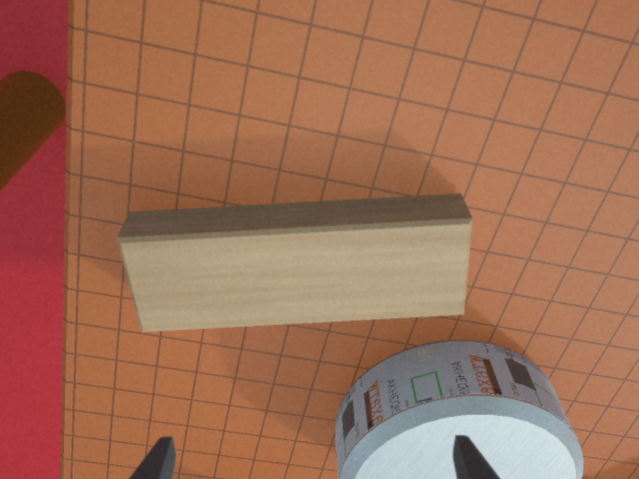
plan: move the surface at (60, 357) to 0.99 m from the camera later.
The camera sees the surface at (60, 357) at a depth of 1.07 m.
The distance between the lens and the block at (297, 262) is 0.18 m.
